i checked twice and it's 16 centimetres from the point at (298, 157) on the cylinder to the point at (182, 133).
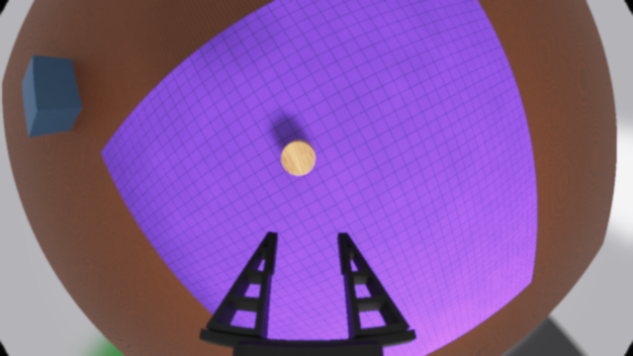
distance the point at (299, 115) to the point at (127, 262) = 204 centimetres
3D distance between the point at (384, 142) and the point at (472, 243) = 23.9 centimetres
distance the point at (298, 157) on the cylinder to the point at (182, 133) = 16 centimetres
